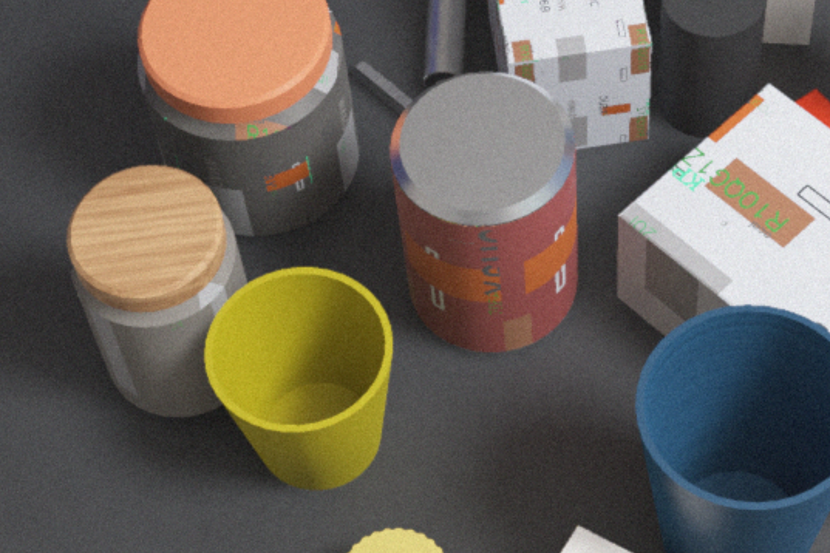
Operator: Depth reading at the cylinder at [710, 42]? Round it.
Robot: Approximately 0.94 m.
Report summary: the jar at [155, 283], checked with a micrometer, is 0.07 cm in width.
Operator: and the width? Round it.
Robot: 0.07 cm can't be right. It looks like about 0.07 m.
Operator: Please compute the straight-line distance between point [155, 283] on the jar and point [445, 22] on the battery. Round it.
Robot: Approximately 0.23 m.
